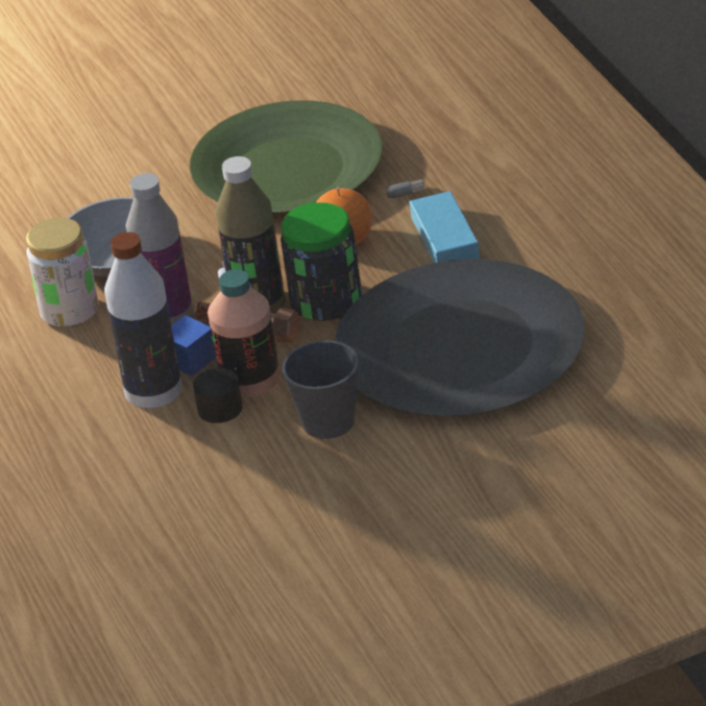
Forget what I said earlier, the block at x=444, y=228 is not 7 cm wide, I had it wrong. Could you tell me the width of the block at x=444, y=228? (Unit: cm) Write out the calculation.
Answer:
Distance from the camera ≈ 348.7 cm
Opposite edges: (423, 241), (465, 219)
Apparent span = sqrt((465 - 423)^2 + (241 - 219)^2) = 47 px
Focal length ≈ 3210 px
True span = distance from the camera * apparent span / focal length = 348.7 * 47 / 3210 = 5.1 cm
